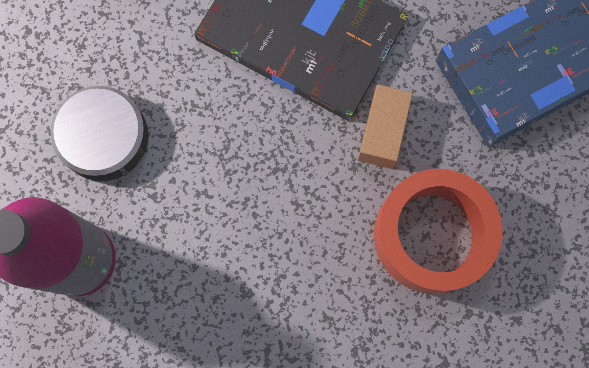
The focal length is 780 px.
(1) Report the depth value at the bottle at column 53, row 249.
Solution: around 568mm
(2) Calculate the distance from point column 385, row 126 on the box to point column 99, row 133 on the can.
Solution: around 261mm
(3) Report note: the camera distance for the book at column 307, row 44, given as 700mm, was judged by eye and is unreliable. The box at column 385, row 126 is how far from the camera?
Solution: around 711mm
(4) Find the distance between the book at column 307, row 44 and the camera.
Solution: around 745mm
